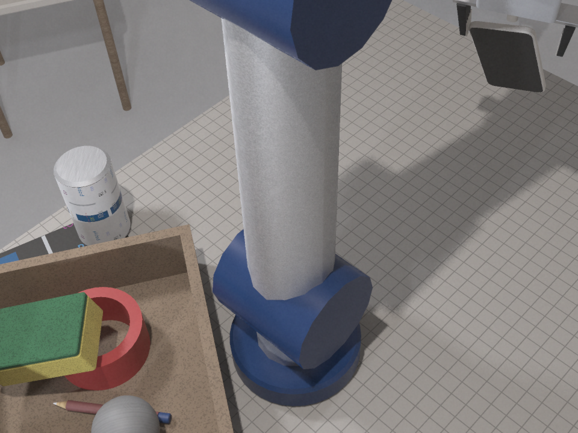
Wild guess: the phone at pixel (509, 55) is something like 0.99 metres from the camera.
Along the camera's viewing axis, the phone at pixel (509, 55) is 0.893 metres out.
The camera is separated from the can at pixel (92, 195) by 0.878 metres.
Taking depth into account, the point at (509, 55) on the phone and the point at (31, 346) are 0.617 metres apart.
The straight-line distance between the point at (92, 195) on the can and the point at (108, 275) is 0.096 metres.
